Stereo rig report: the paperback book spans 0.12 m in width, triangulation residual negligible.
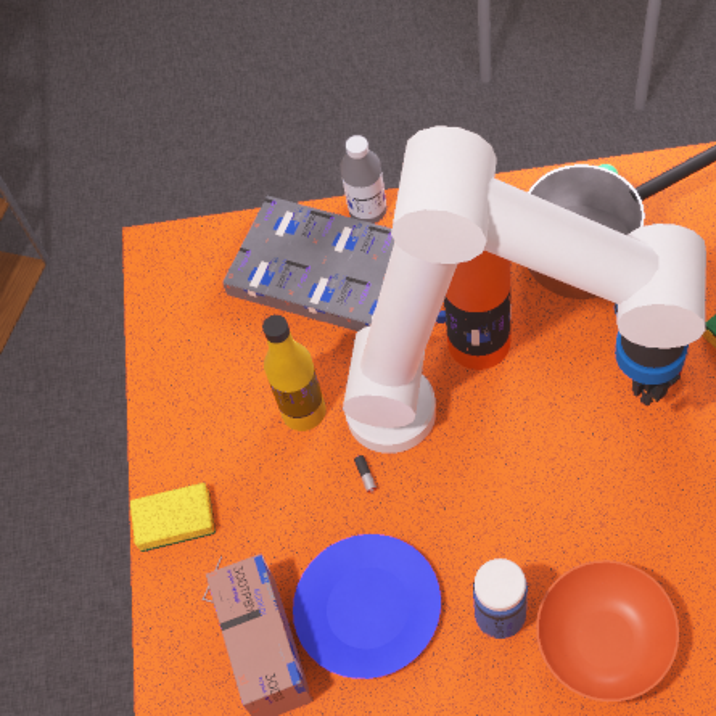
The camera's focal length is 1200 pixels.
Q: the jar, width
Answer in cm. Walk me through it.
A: Distance from the camera: about 136.9 cm
Edges: (473, 598), (526, 598)
Size in the image = 526 - 473 = 53 px
Real size = distance from the camera * size in the image / focal length = 136.9 * 53 / 1200 = 6.0 cm
